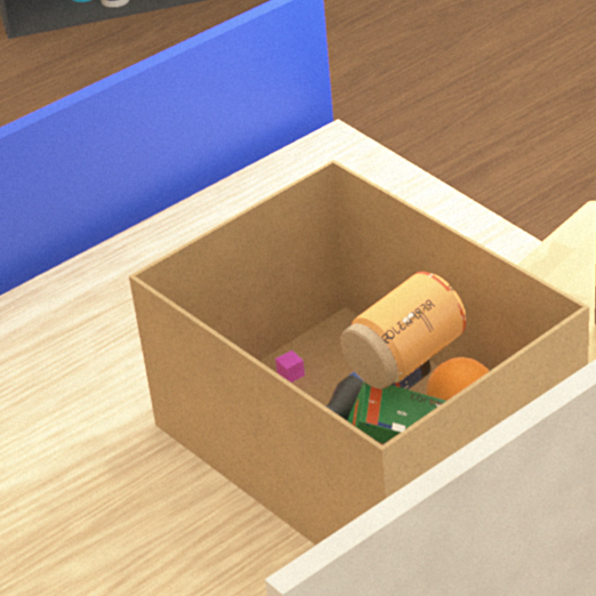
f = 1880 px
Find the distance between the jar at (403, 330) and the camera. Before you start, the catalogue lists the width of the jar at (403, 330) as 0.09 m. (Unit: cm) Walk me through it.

Physical span: about 9.0 cm, as given
Endpoints: (381, 300), (426, 360)
Span in pixels = sqrt((426 - 381)^2 + (360 - 300)^2) = 75 px
Depth = focal length * physical span / span in pixels = 1880 * 9.0 / 75 = 225.6 cm
